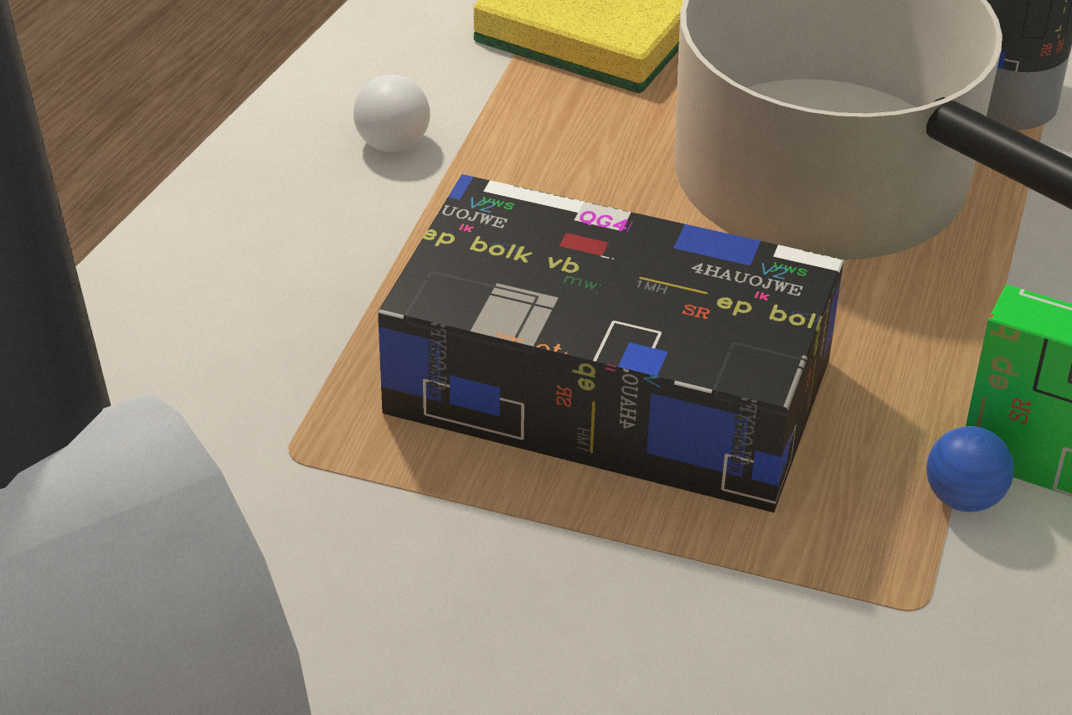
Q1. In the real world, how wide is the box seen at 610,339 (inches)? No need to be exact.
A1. roughly 5 inches

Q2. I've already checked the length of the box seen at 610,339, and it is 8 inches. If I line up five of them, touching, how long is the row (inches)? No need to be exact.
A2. 40 inches

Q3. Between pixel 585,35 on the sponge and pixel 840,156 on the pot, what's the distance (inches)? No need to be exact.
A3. roughly 8 inches

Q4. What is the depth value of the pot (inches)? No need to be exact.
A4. roughly 42 inches

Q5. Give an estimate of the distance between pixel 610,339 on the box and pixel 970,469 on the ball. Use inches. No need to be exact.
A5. roughly 7 inches

